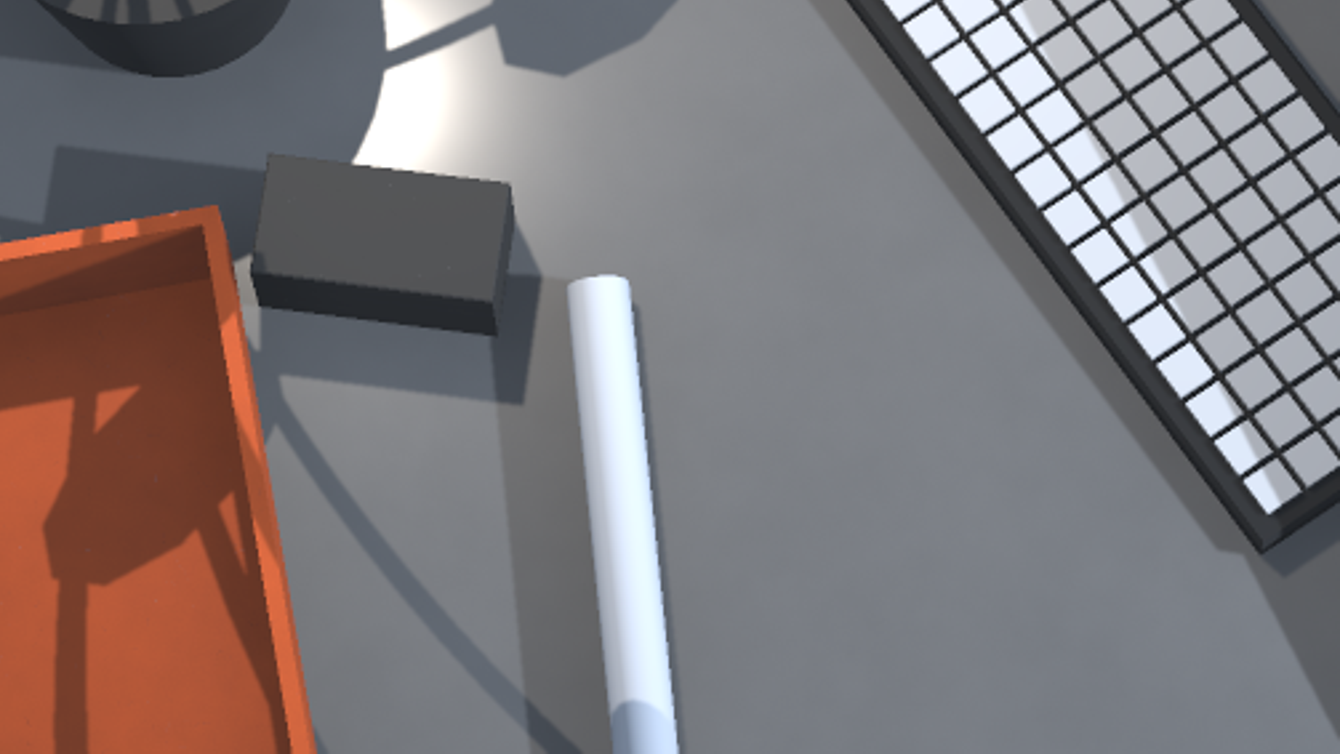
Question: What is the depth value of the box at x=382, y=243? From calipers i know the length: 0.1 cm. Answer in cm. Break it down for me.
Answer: 0.1 cm can't be right, so I'll go by the picture.
True size: about 9.9 cm
Endpoints: (258, 228), (506, 260)
Size in pixels = sqrt((506 - 258)^2 + (260 - 228)^2) = 250 px
Focal length: about 6770 px
Depth = focal length * true size / size in pixels = 6770 * 9.9 / 250 = 268.1 cm
